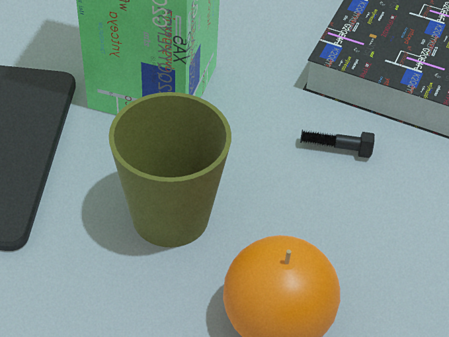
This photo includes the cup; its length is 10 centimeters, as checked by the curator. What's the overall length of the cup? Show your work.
Real size ≈ 10.0 cm (given)
So the length is 10.0 cm.
